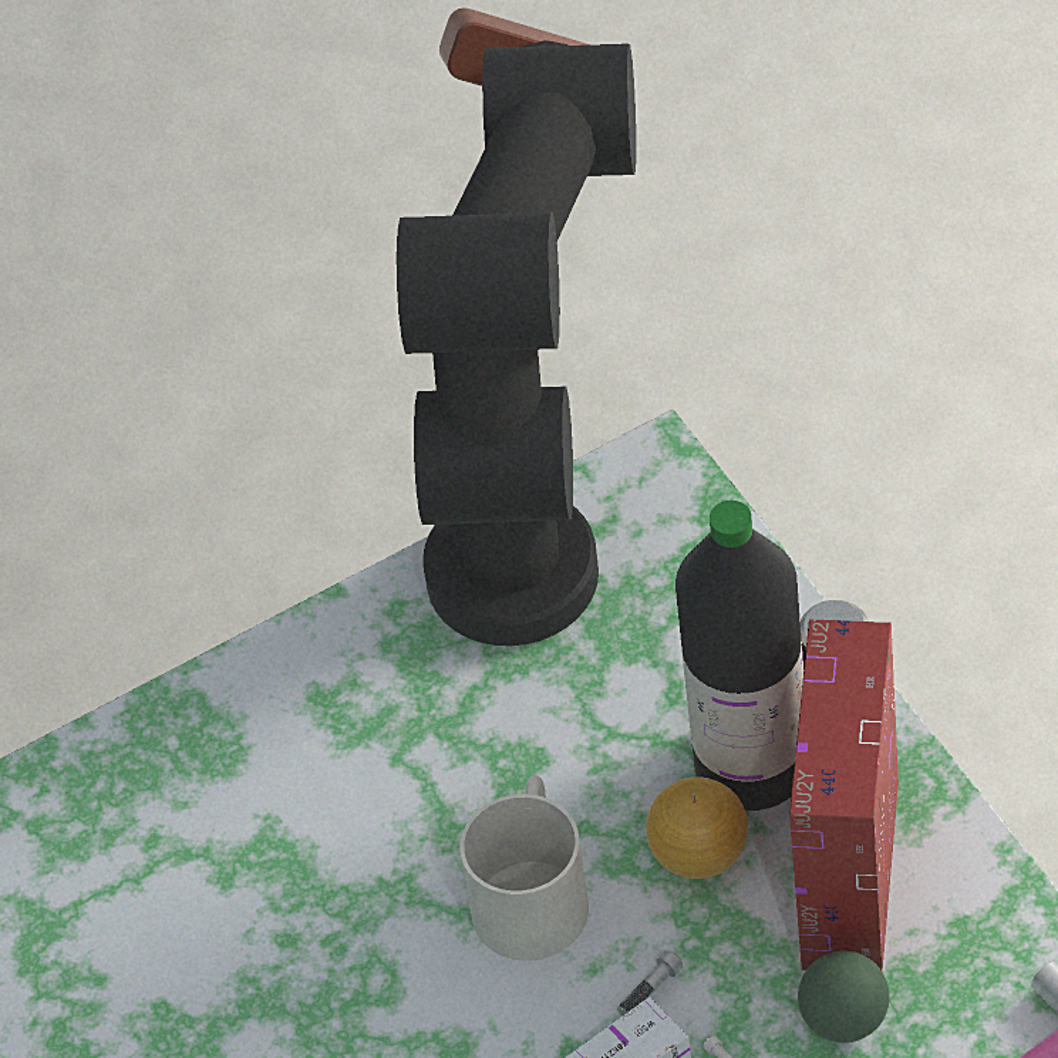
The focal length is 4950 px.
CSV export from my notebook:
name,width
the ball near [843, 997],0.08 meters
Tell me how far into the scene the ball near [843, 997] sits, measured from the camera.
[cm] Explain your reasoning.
Physical size ≈ 8.0 cm (as stated)
Edges: (798, 997), (889, 997)
Size in the image = 889 - 798 = 91 px
Distance = focal length × physical size / size in the image = 4950 × 8.0 / 91 = 435.2 cm
